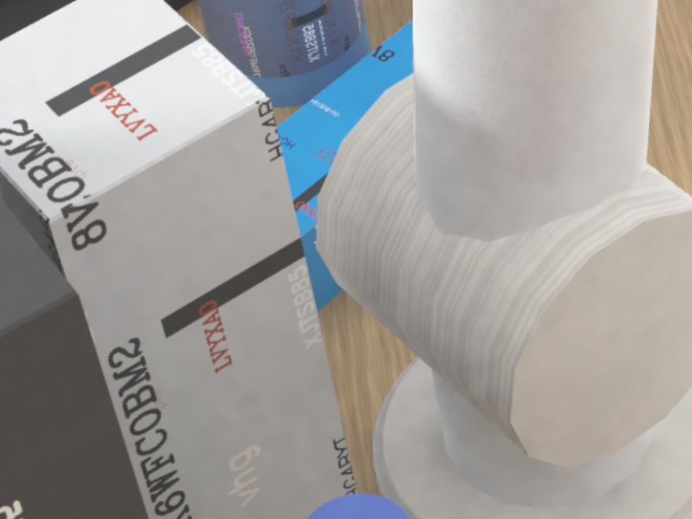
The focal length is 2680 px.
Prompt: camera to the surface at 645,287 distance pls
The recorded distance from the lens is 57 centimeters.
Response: In camera coordinates, the surface at 645,287 has a depth of 57 centimeters.

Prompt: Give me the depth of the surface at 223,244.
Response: Along the camera's viewing axis, the surface at 223,244 is 55.8 centimeters out.

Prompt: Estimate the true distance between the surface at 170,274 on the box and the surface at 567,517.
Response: In the real scene, the surface at 170,274 on the box and the surface at 567,517 are separated by 12.4 centimeters, point to point.

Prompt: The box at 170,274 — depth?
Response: Measured from the camera, the box at 170,274 is 55.4 centimeters away.

